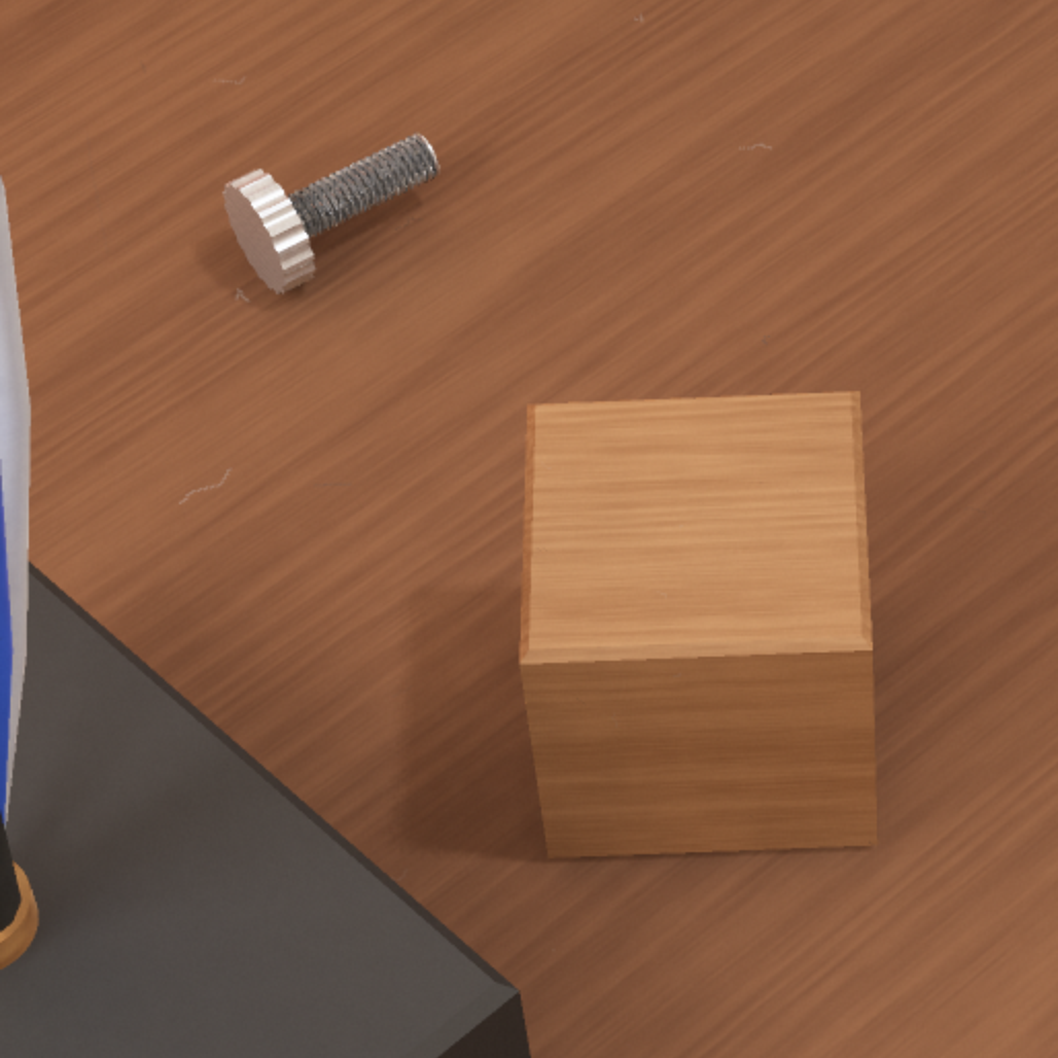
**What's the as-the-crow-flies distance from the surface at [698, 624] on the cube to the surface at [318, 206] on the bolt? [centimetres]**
roughly 13.6 cm

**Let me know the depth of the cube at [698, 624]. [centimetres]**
roughly 46.5 cm

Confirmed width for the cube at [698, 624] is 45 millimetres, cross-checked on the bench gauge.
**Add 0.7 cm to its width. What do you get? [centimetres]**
5.2 cm

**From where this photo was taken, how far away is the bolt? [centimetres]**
roughly 56.2 cm

